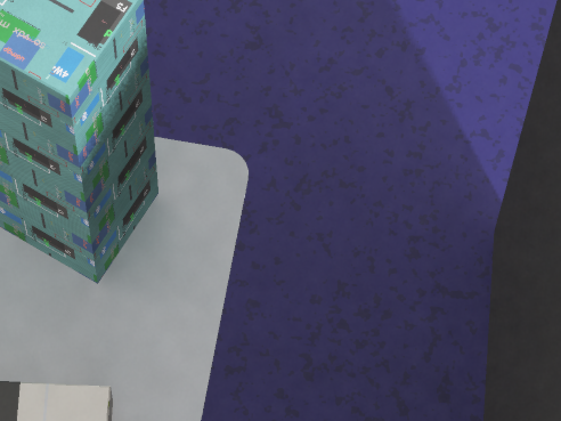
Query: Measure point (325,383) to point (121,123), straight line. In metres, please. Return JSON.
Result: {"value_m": 0.872}
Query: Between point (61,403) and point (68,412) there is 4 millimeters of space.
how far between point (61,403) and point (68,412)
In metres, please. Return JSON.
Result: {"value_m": 0.004}
